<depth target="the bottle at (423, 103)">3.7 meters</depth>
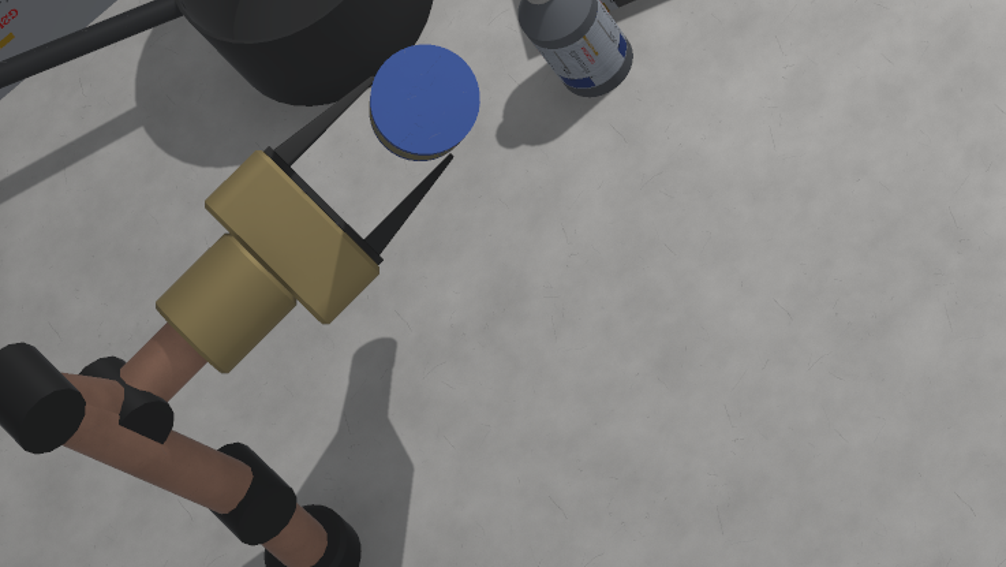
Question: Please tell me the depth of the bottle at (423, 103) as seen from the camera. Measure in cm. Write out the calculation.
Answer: Depth ≈ 370.0 cm (given)
No estimate is needed, so the answer is 370.0 cm.
